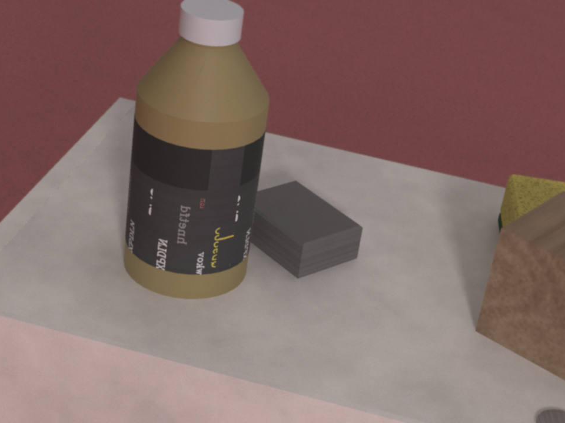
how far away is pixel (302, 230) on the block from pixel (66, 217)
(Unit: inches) 5.2 inches
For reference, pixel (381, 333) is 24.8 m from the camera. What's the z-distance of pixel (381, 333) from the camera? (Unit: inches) Roughly 24.8 inches. The 24.8 m figure must have the wrong number or unit.
